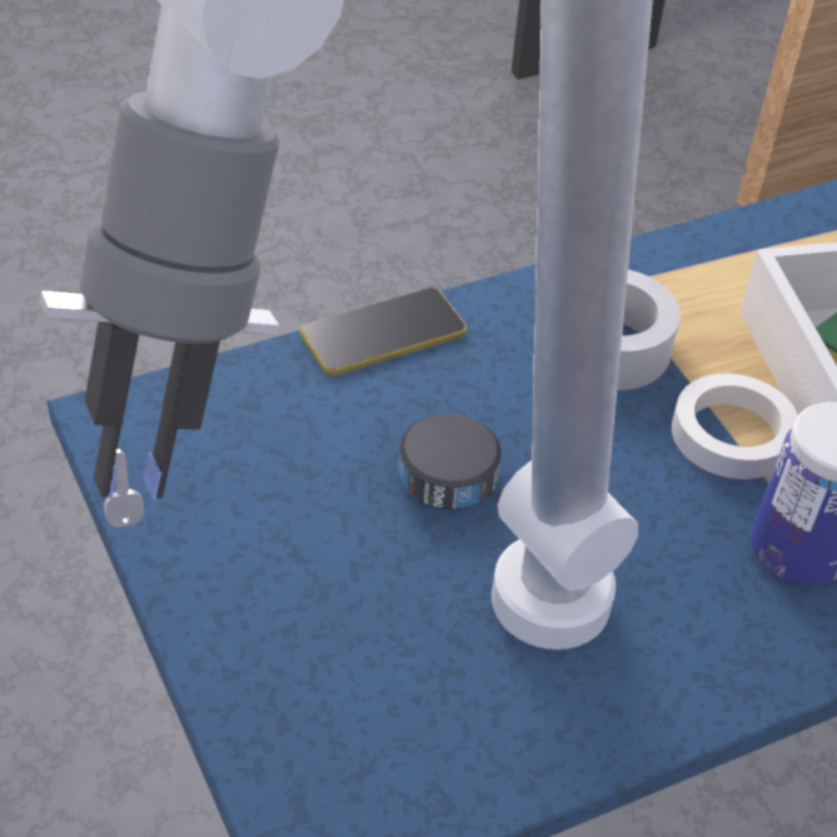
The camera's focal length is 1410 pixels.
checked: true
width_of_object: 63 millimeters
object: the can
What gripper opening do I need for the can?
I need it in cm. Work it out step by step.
Actual size ≈ 6.3 cm (as stated)
So the width is 6.3 cm.
